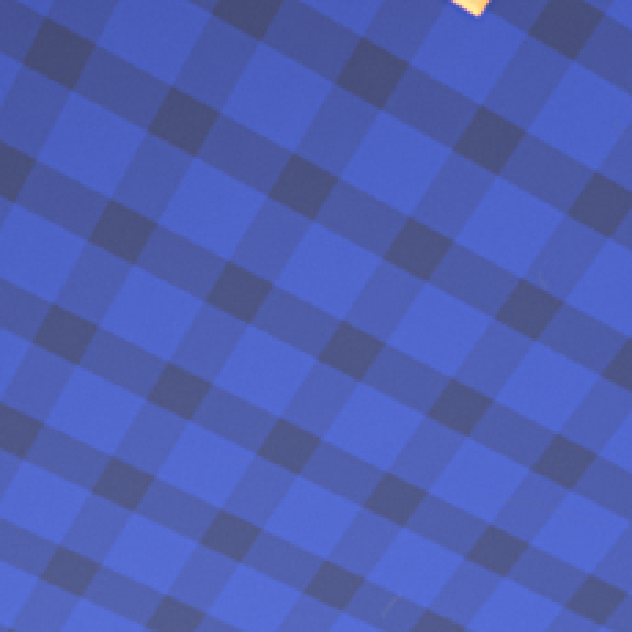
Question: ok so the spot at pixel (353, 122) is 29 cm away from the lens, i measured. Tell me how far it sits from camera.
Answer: The depth is 29 cm.

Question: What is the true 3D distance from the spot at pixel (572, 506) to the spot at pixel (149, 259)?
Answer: I get 11.1 cm.

